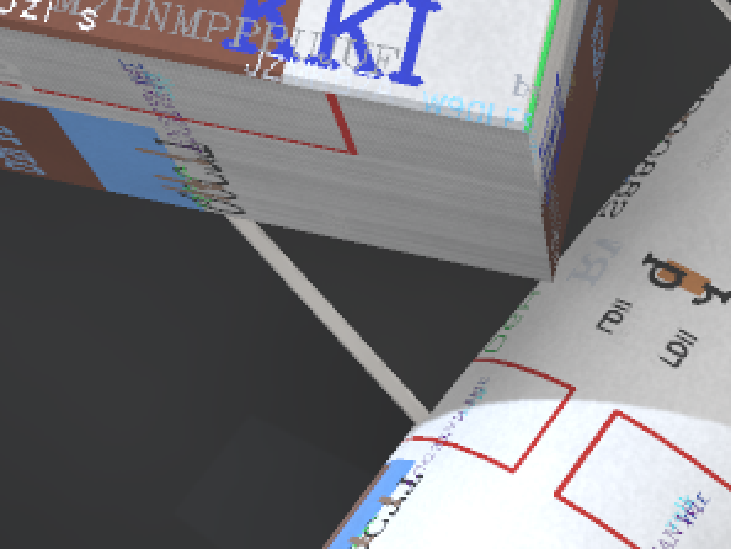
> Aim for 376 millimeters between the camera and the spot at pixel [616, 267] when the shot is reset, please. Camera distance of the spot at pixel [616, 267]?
approx. 322 millimeters
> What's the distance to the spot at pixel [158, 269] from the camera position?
approx. 371 millimeters
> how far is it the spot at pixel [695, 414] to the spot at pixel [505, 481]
approx. 25 millimeters
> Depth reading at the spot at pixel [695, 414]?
approx. 308 millimeters
